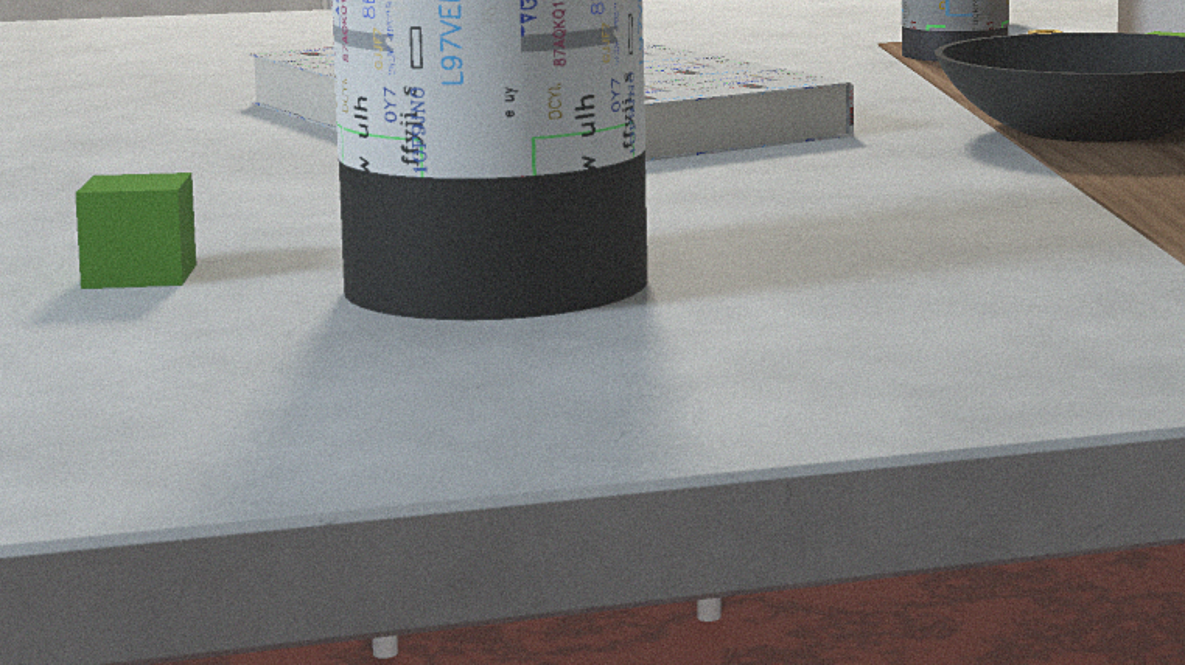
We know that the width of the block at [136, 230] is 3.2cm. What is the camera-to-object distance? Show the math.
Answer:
Physical span = 3.2 cm, as given
Opposite edges: (78, 232), (193, 228)
Span in pixels = √((193 - 78)² + (232 - 228)²) = 115 px
Focal length ≈ 2420 px
Depth = focal length × physical span / span in pixels = 2420 × 3.2 / 115 = 67.3 cm
